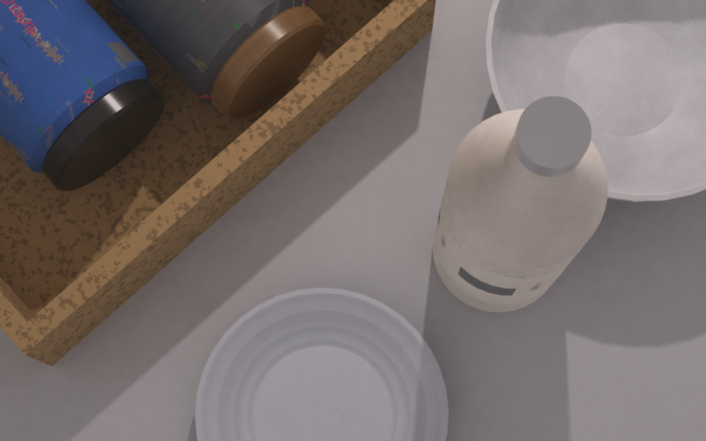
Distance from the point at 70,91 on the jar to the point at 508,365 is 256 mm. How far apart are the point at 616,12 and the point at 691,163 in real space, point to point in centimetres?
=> ~9.2 cm
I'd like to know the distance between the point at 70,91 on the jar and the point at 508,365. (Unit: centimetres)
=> 25.6 cm
